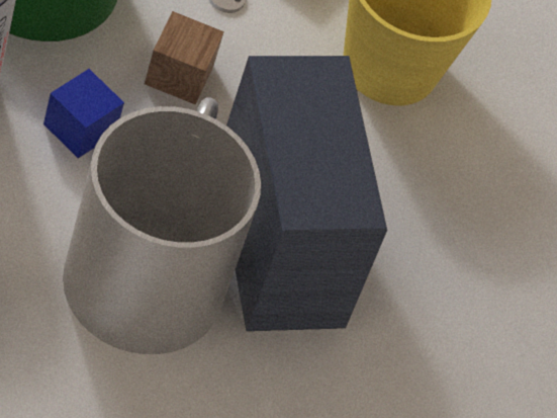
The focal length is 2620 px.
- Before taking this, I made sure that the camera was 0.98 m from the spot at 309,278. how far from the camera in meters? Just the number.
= 0.98
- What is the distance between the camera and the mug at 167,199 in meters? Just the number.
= 1.01
